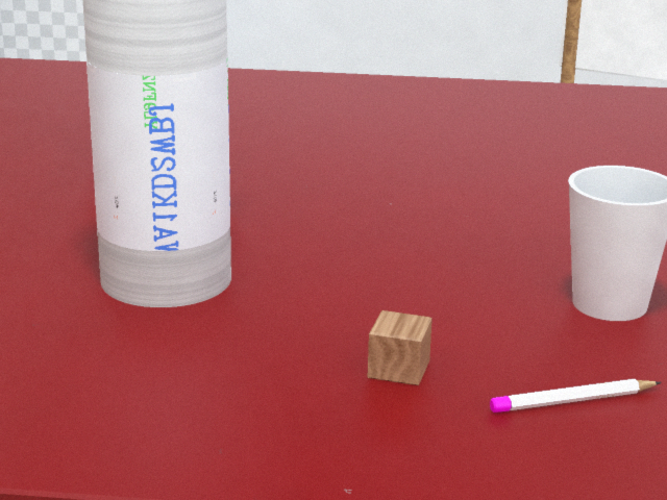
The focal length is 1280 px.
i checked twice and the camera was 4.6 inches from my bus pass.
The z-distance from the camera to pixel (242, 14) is 159 inches.
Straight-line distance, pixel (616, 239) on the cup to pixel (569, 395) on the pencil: 5 inches.
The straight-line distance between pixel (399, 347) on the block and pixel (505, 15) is 120 inches.
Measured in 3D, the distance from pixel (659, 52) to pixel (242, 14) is 72 inches.
